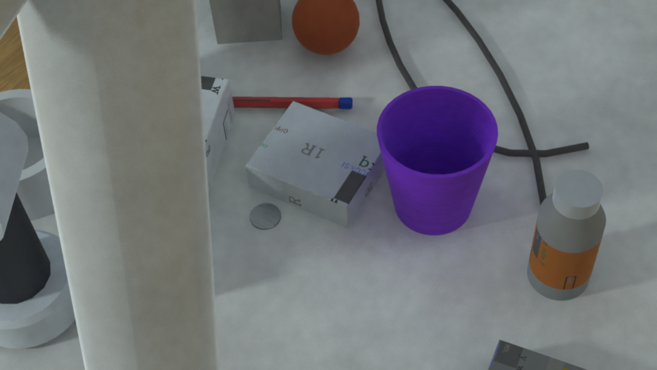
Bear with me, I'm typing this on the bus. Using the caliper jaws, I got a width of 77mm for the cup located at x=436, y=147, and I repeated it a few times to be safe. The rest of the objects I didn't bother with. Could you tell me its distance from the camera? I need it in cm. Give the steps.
True size = 7.7 cm (your figure)
Edge pixels: (377, 137), (483, 177)
Size in pixels = sqrt((483 - 377)^2 + (177 - 137)^2) = 113 px
Focal length ≈ 1030 px
Depth = focal length * true size / size in pixels = 1030 * 7.7 / 113 = 70.2 cm
